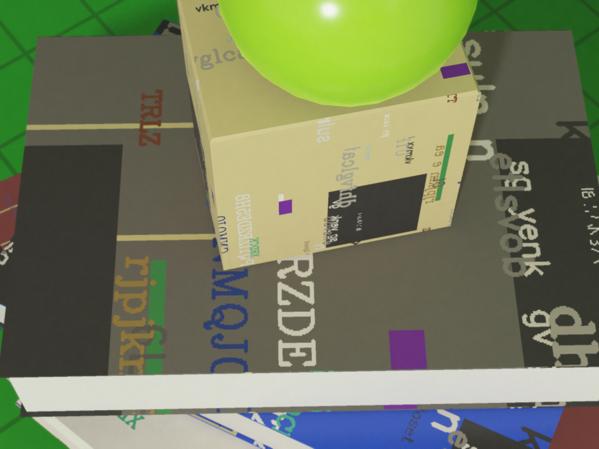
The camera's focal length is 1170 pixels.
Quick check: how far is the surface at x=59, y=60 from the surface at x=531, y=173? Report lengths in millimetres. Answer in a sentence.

I'd say 159mm.

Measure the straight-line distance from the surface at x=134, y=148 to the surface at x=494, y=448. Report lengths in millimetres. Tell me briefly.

Close to 146mm.

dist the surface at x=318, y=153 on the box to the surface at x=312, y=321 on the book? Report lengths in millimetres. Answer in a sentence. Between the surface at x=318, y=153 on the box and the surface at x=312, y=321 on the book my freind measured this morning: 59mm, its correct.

It comes to 59mm.

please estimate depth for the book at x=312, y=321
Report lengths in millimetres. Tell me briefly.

339mm.

